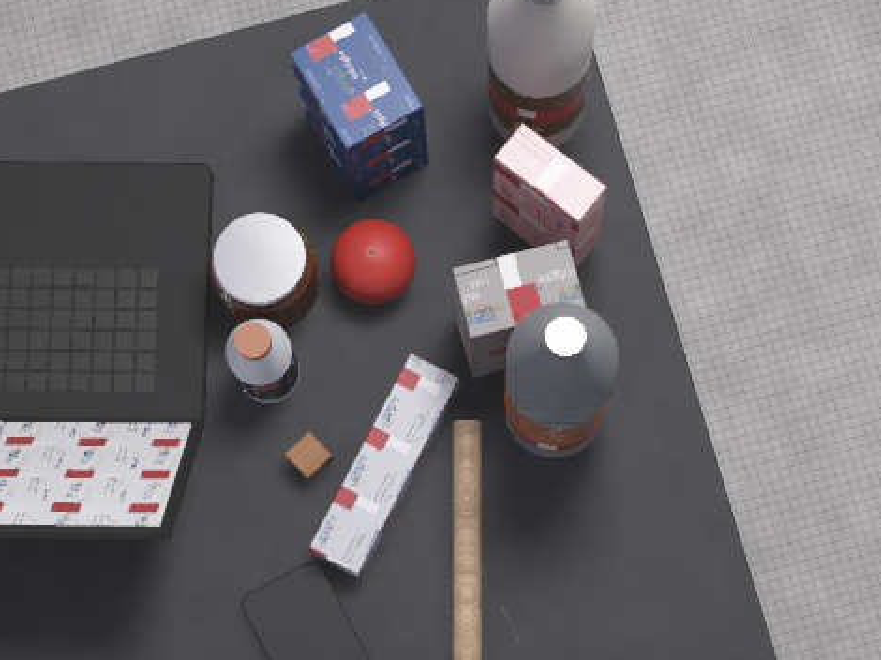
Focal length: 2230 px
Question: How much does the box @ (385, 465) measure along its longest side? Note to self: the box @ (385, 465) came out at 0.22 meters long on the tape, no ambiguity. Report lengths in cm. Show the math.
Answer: Real size = 22.0 cm, as given
No estimate is needed, so the answer is 22.0 cm.
